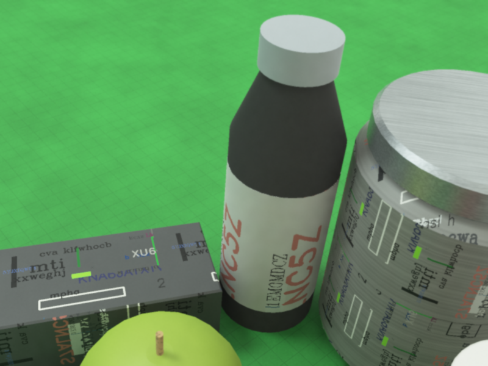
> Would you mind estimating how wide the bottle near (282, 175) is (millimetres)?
~45 millimeters
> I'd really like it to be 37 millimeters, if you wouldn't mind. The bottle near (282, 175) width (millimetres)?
~45 millimeters
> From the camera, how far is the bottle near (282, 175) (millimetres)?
~220 millimeters
